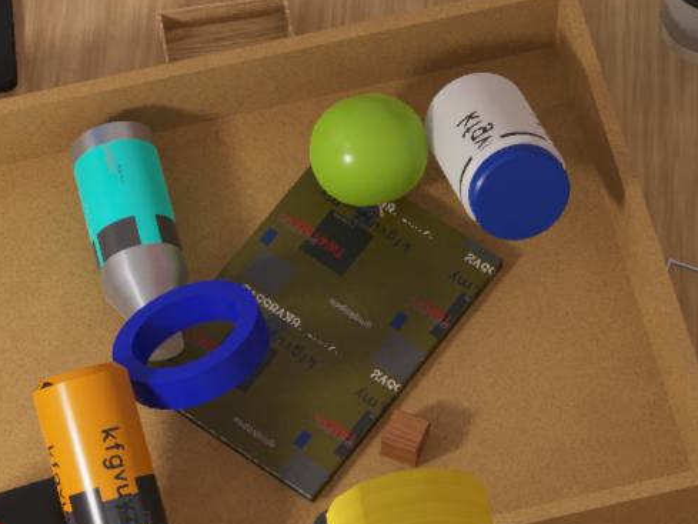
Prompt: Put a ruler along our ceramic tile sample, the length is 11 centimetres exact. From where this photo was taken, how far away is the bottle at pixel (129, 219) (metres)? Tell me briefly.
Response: The bottle at pixel (129, 219) has a depth from the camera of 2.38 meters.

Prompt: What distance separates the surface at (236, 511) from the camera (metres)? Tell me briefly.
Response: Measured from the camera, the surface at (236, 511) is 2.35 meters away.

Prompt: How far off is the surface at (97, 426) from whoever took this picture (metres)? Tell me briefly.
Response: Relative to the camera, the surface at (97, 426) sits at a depth of 2.24 meters.

